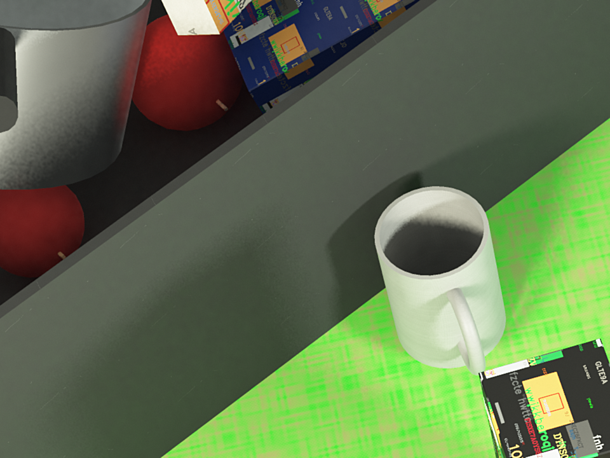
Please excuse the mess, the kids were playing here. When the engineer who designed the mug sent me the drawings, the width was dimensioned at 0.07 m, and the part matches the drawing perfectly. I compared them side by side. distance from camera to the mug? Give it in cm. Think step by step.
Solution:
Physical size ≈ 7.0 cm (from the question)
Endpoints: (387, 293), (496, 272)
Apparent size = √((496 - 387)² + (293 - 272)²) = 111 px
Focal length ≈ 2700 px
Depth = focal length · physical size / apparent size = 2700 · 7.0 / 111 = 170.3 cm
